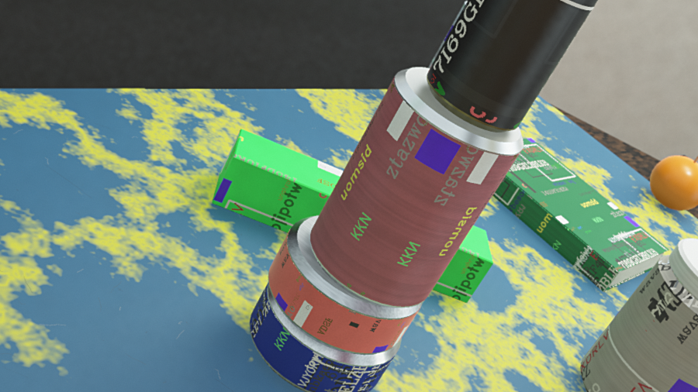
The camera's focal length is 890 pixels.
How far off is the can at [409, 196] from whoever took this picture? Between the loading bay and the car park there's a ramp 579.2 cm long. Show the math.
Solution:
Physical size: about 7.1 cm
Endpoints: (351, 156), (469, 232)
Size in pixels = sqrt((469 - 351)^2 + (232 - 156)^2) = 140 px
Depth = focal length * physical size / size in pixels = 890 * 7.1 / 140 = 45.1 cm
